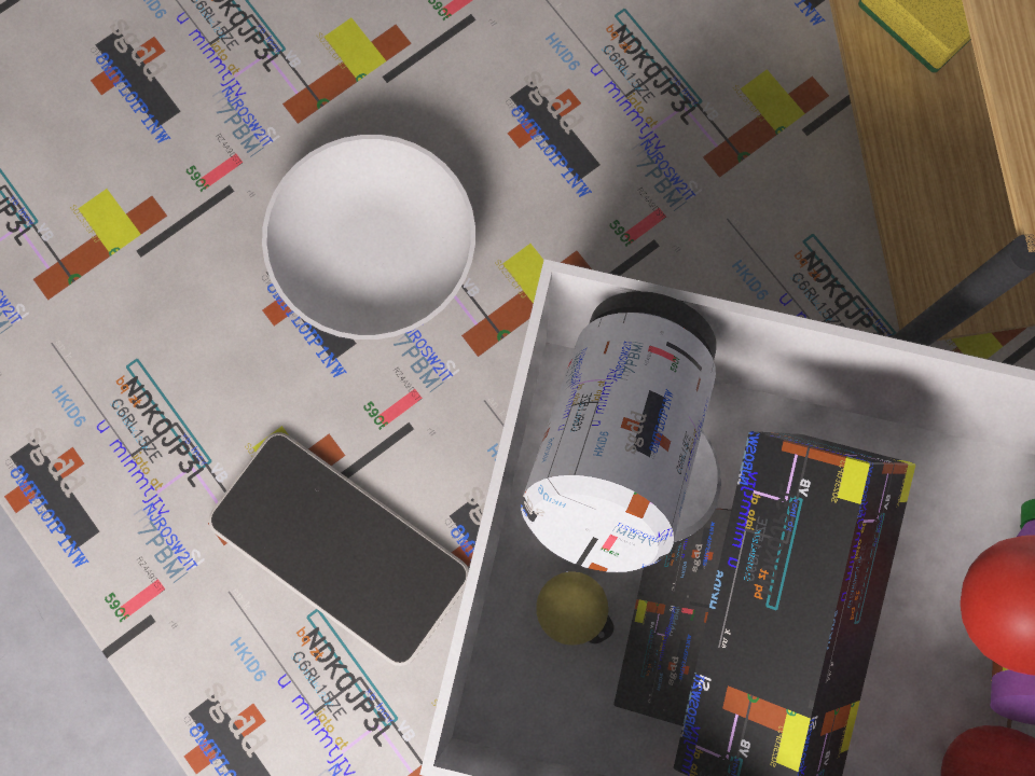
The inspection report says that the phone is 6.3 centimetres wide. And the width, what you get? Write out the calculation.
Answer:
True span = 6.3 cm (your figure)
So the width is 6.3 cm.
